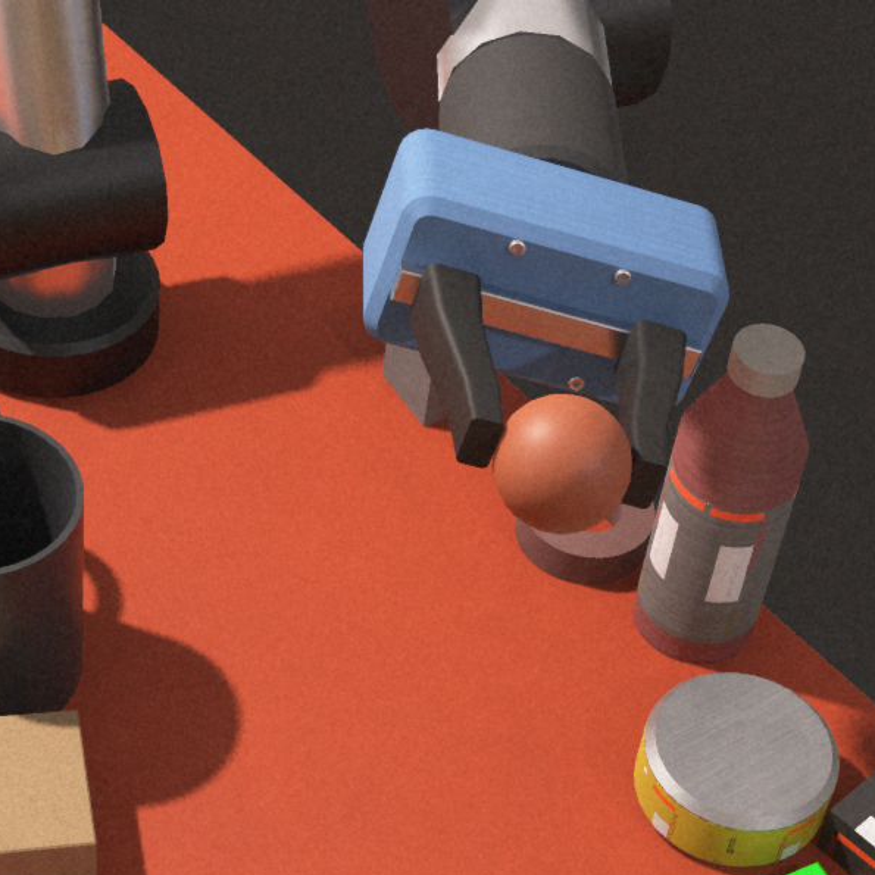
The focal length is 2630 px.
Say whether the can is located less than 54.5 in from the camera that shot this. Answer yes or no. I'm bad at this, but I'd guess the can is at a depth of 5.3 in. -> Yes.
